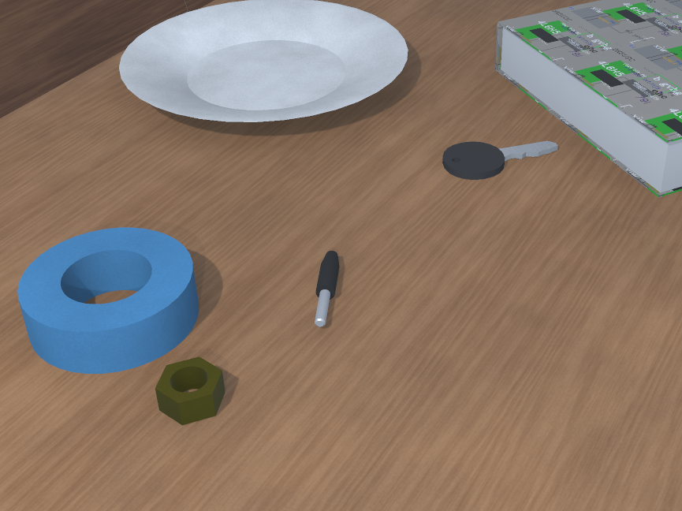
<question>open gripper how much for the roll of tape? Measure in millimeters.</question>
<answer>59</answer>
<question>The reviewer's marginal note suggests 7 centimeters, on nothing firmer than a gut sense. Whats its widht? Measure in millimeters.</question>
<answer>59</answer>
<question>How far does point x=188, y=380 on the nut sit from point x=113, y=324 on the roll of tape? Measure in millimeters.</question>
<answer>32</answer>
